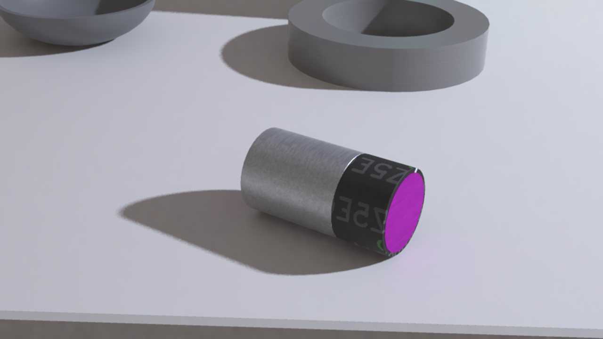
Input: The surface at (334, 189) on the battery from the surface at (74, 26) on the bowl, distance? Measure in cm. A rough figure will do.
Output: 24 cm
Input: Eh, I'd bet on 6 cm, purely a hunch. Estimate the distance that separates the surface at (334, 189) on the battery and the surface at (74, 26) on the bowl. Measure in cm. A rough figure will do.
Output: 24 cm
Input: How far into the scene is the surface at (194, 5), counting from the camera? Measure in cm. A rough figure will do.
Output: 59 cm
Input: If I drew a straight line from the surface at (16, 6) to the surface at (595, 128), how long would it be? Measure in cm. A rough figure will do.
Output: 35 cm
